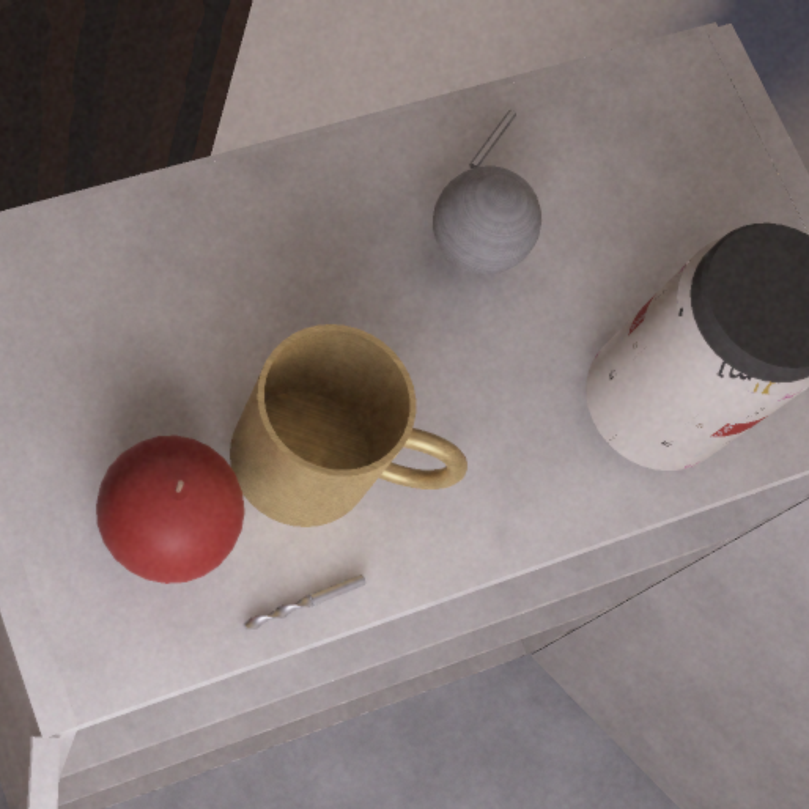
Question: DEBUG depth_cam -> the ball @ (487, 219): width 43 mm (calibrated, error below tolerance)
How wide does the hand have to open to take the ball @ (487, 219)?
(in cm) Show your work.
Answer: Real size ~ 4.3 cm (as stated)
No estimate is needed, so the answer is 4.3 cm.
